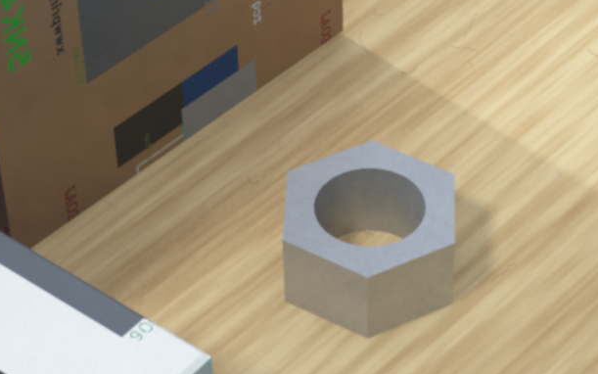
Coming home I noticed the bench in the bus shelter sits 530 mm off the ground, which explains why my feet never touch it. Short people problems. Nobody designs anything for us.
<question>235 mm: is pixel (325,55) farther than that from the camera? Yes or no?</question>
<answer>Yes.</answer>
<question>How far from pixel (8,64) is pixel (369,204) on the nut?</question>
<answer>It's about 61 mm.</answer>
